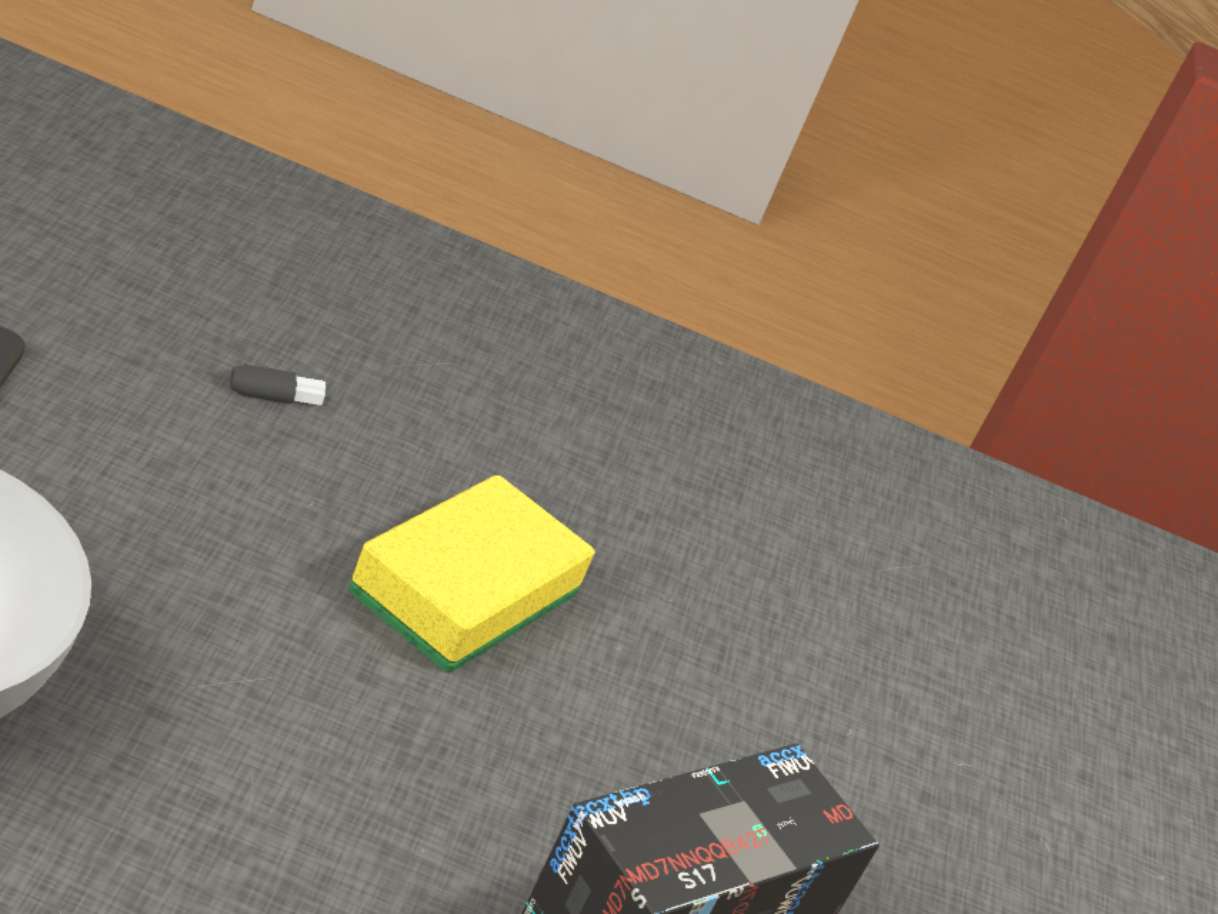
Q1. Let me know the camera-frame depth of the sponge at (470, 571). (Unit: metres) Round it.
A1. approximately 0.94 m

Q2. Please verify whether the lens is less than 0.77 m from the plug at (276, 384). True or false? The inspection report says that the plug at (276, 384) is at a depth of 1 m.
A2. false

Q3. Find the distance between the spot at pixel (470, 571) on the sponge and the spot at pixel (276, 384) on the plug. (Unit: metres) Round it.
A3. approximately 0.16 m

